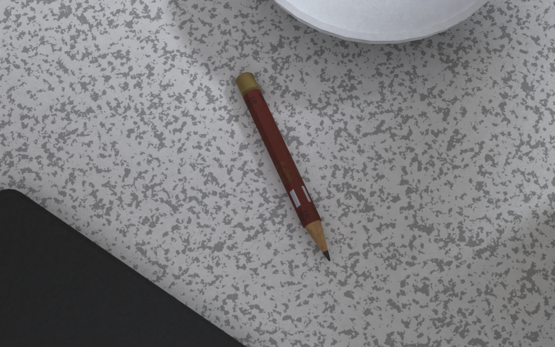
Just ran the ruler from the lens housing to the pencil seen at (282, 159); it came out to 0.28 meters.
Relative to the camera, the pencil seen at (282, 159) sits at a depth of 0.28 meters.
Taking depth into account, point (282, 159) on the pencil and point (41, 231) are 0.07 meters apart.
